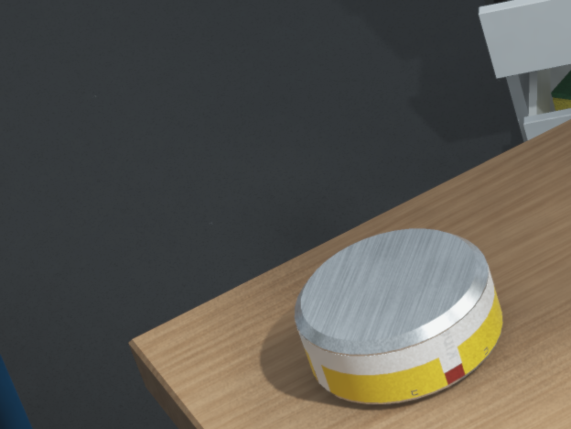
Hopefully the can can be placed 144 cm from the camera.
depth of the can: 118.2 cm
